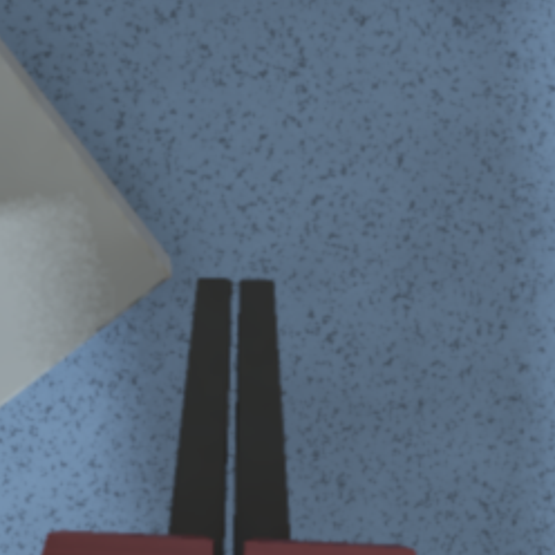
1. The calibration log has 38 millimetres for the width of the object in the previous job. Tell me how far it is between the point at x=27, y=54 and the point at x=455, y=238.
about 100 millimetres
